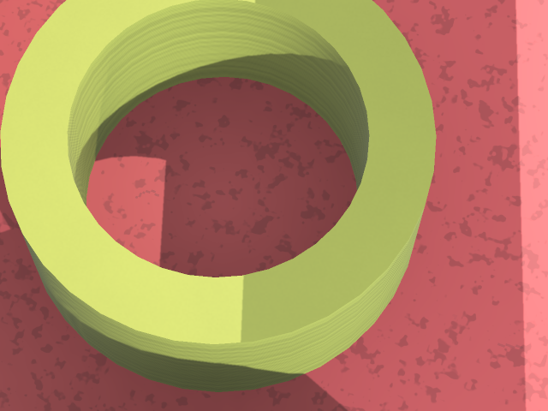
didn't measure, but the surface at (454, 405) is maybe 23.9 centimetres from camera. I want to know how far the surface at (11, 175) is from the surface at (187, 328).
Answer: Around 6 centimetres, point to point.
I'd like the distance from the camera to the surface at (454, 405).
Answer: Its depth is about 43 centimetres.
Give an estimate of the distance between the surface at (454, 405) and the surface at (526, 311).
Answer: Roughly 3.3 centimetres in a straight line.
